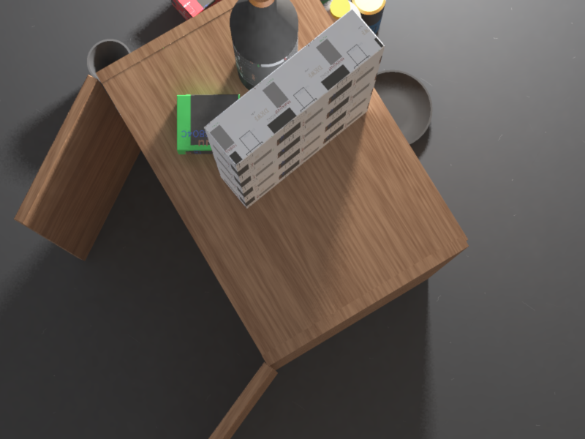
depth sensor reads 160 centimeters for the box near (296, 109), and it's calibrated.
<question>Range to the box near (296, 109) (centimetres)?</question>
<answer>It's 160 centimeters, as stated.</answer>
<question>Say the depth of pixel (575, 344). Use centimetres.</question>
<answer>253 centimeters from the camera.</answer>
